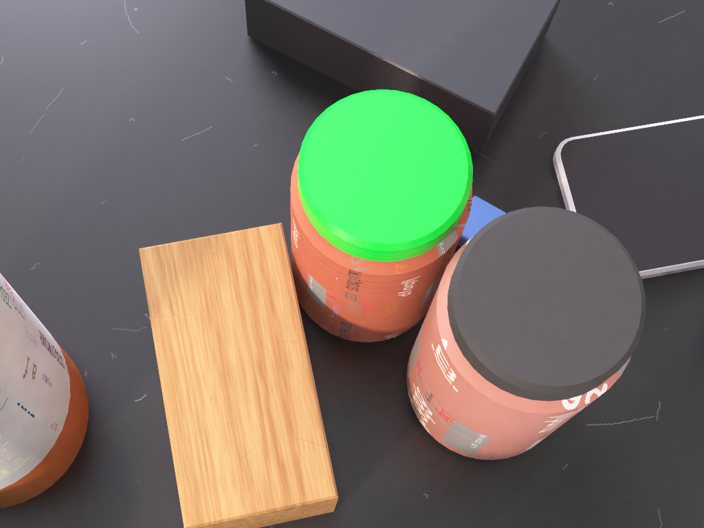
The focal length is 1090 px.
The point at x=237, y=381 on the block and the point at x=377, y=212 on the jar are 9.3cm apart.
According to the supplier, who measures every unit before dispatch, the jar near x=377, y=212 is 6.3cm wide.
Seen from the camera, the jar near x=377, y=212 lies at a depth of 36.7cm.
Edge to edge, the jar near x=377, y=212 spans 6.3cm.
